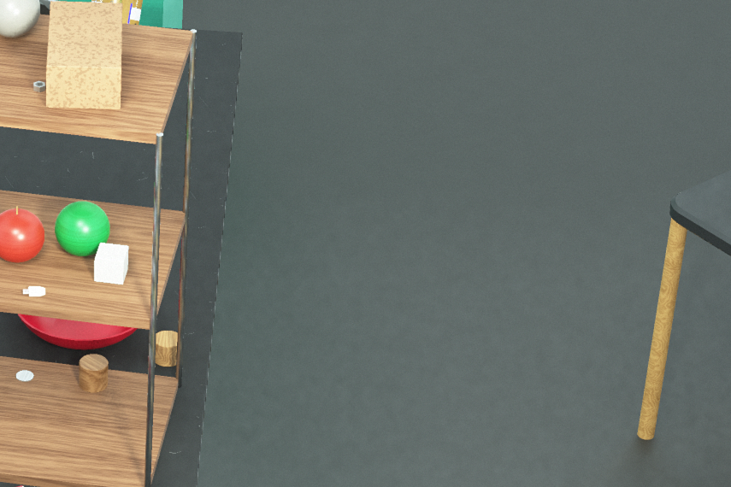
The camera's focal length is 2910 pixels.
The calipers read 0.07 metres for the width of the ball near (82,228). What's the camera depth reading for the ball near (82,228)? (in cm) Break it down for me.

Actual size = 7.0 cm (given)
Edge pixels: (62, 247), (101, 209)
Apparent size = √((101 - 62)² + (247 - 209)²) = 54 px
Distance from the camera = focal length × actual size / apparent size = 2910 × 7.0 / 54 = 377.2 cm
